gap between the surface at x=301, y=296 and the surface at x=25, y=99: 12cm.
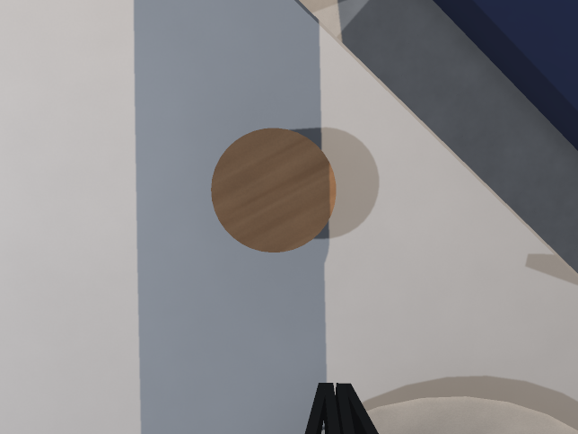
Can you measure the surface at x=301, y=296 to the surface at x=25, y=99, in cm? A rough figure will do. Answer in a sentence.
As the crow flies, the surface at x=301, y=296 to the surface at x=25, y=99 is 12cm.

